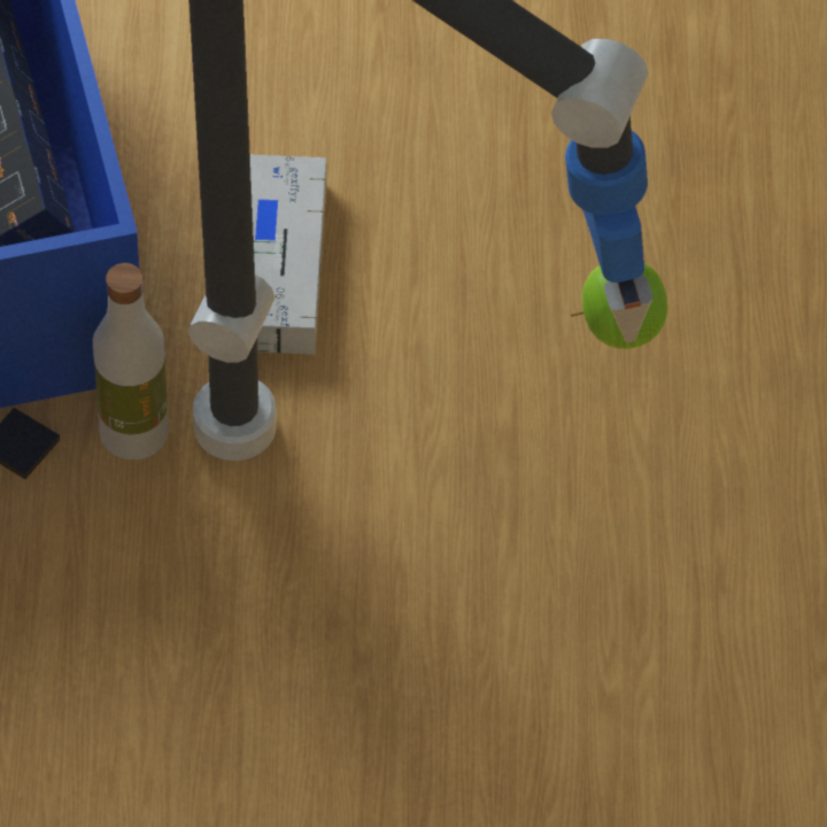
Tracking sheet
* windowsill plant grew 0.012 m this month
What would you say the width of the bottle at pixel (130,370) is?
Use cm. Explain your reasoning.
Depth ≈ 369.5 cm
Edges: (94, 363), (164, 359)
Size in the image = √((164 - 94)² + (363 - 359)²) = 70 px
Focal length ≈ 4390 px
Actual size = depth · size in the image / focal length = 369.5 · 70 / 4390 = 5.9 cm
